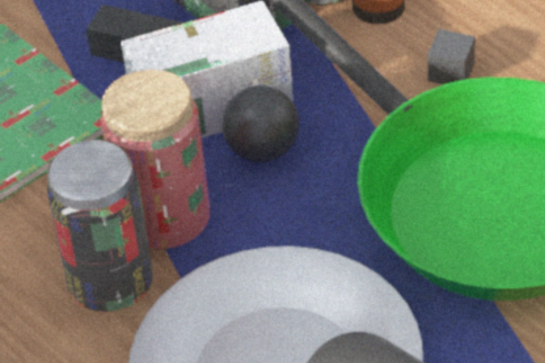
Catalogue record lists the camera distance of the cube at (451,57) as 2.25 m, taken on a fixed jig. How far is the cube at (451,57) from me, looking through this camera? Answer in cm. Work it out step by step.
Distance from the camera = 225.0 cm (as stated)
So the depth is 225.0 cm.
